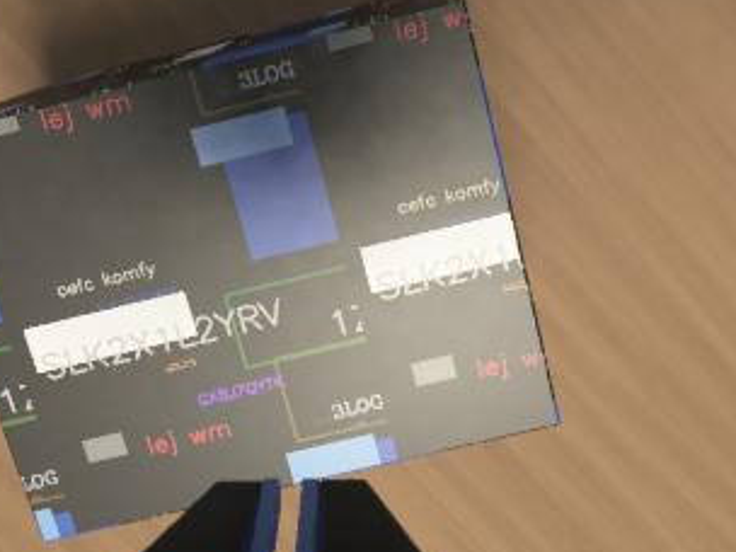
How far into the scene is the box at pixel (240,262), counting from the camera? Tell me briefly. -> Around 211 mm.
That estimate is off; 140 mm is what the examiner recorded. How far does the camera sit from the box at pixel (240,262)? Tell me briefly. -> 140 mm from the camera.
